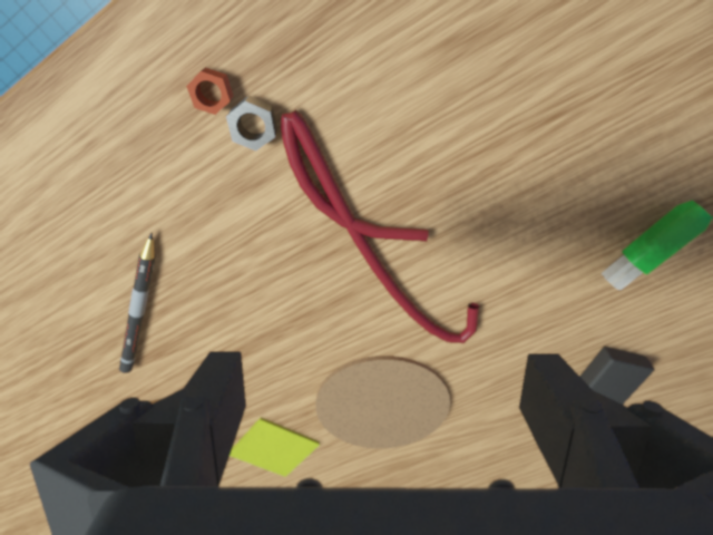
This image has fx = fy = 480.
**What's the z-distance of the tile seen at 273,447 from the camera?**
About 13.8 inches.

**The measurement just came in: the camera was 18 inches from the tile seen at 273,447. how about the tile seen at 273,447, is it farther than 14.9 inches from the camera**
Yes.

